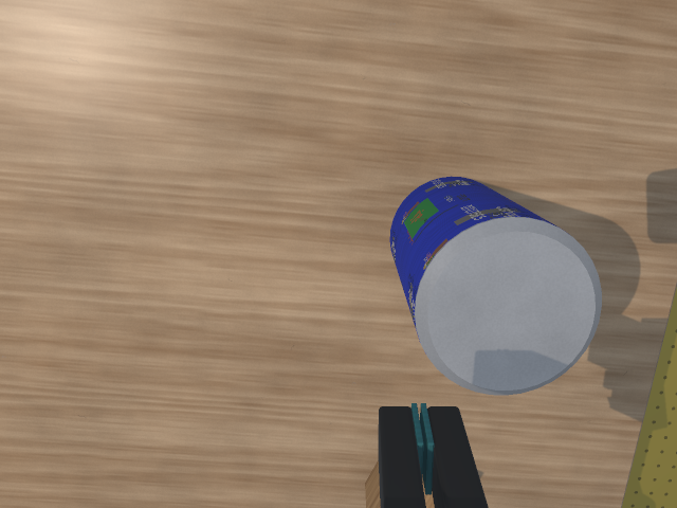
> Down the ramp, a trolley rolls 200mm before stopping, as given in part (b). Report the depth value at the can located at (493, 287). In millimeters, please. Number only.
189
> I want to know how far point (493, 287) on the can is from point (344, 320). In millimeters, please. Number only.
145
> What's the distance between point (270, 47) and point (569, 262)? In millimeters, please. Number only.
184
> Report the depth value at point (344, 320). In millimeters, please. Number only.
323
